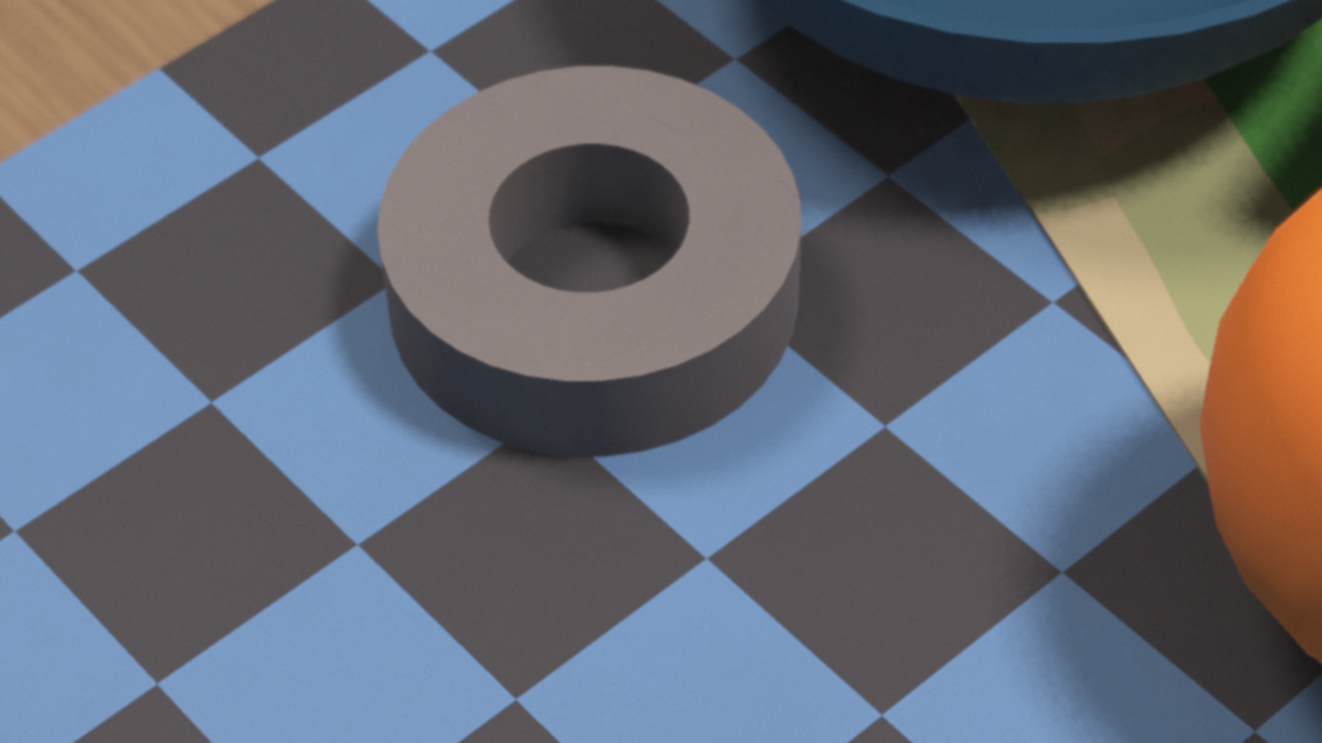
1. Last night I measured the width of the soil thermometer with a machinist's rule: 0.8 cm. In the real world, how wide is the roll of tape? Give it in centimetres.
6.6
